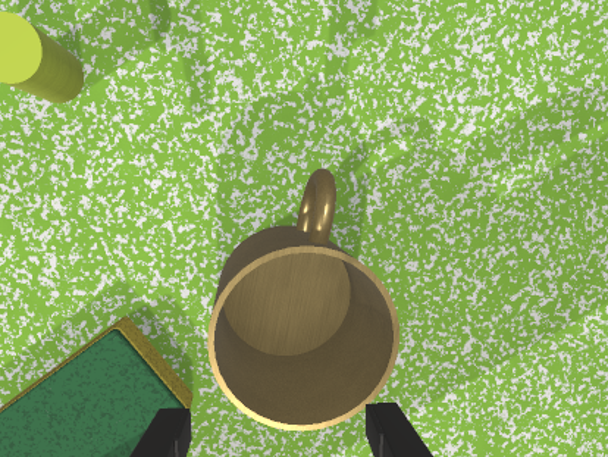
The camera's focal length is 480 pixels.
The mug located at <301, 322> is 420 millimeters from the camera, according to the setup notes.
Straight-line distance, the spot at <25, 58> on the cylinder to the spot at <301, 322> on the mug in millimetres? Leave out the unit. 282
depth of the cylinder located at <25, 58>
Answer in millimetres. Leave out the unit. 302
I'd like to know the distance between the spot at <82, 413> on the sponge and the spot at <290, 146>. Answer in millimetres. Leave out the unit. 275
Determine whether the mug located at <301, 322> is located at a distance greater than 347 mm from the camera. Yes.
